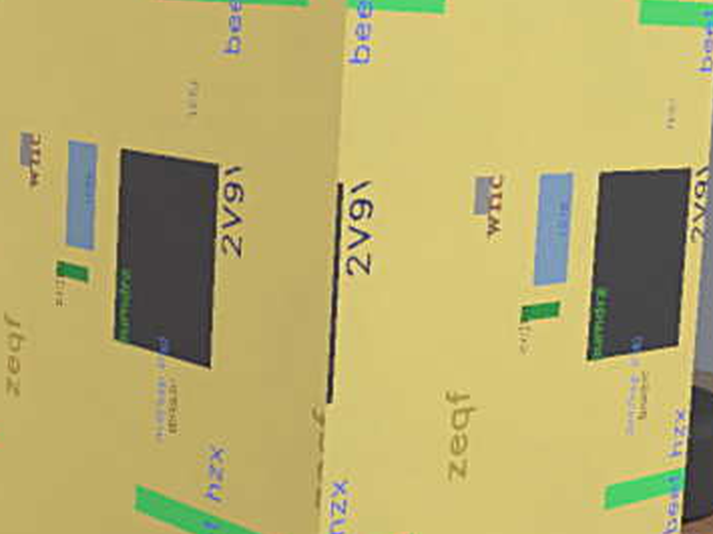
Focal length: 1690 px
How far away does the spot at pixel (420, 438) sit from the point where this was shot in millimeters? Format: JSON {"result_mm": 159}
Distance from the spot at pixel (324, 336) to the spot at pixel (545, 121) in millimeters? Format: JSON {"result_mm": 33}
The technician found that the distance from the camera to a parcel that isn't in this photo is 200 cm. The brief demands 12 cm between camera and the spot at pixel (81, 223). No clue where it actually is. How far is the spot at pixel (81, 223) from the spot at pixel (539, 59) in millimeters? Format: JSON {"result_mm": 51}
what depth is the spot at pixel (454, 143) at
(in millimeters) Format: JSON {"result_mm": 156}
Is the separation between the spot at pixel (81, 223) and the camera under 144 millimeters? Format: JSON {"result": false}
